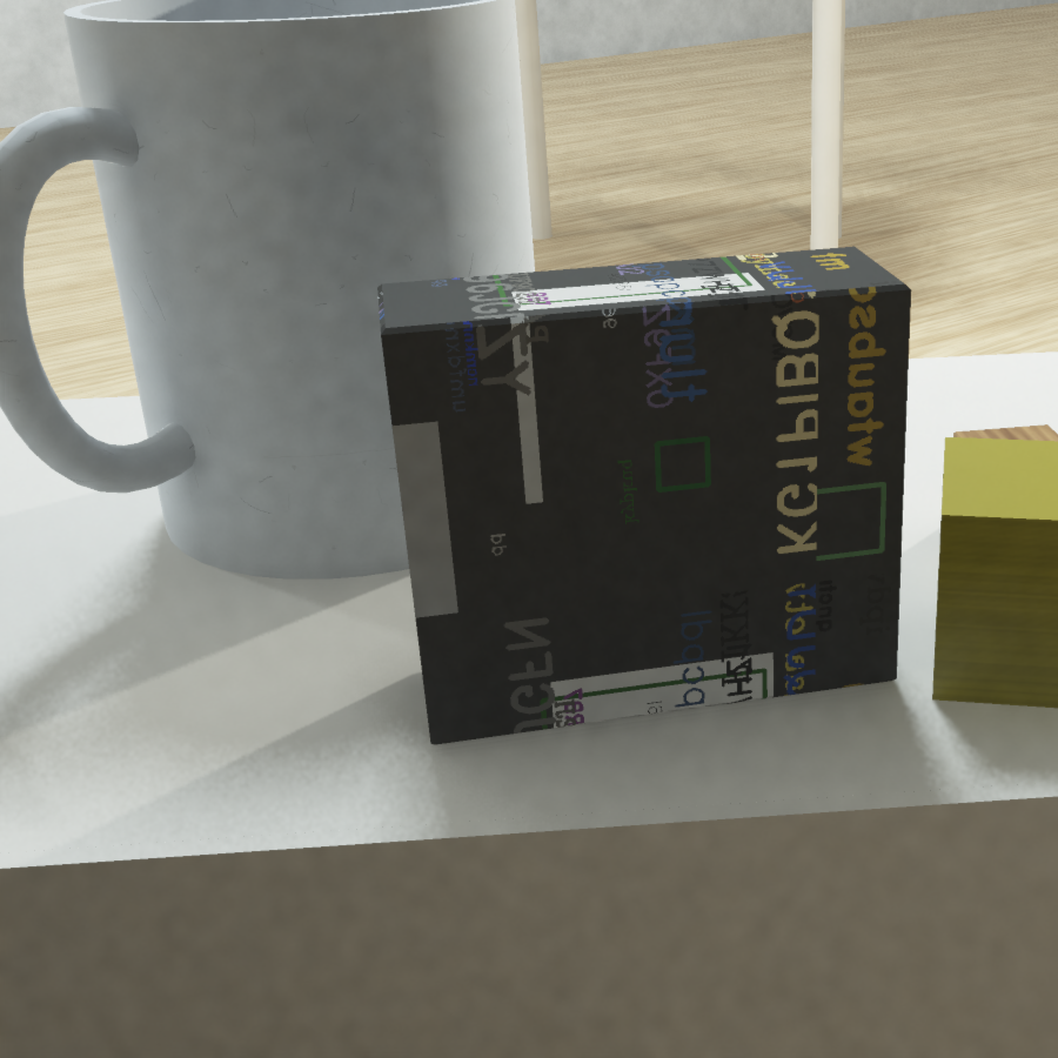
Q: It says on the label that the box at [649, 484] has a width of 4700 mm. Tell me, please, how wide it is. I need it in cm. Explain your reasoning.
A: 4700 mm can't be right, so I'll go by the picture.
Depth ≈ 24.1 cm
Endpoints: (404, 514), (903, 473)
Apparent size = √((903 - 404)² + (514 - 473)²) = 501 px
Focal length ≈ 1440 px
Real size = depth · apparent size / focal length = 24.1 · 501 / 1440 = 8.4 cm
